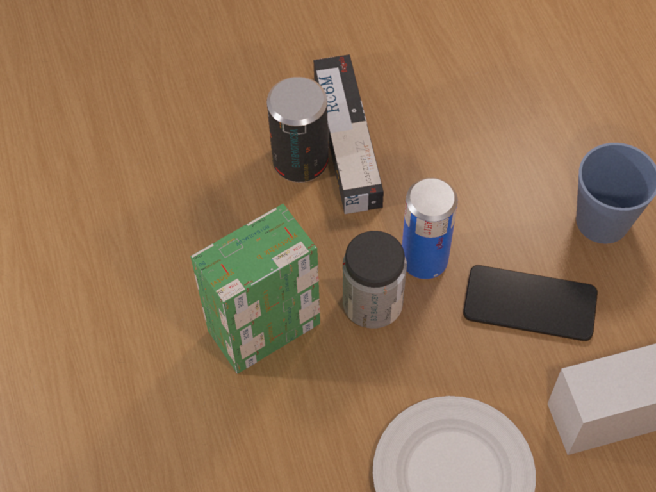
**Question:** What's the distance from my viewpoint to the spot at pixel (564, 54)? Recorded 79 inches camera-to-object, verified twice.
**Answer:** 79 inches

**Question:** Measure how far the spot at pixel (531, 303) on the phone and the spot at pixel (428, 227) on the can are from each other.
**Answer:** about 8.9 inches

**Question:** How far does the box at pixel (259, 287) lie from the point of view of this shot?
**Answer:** about 60.9 inches

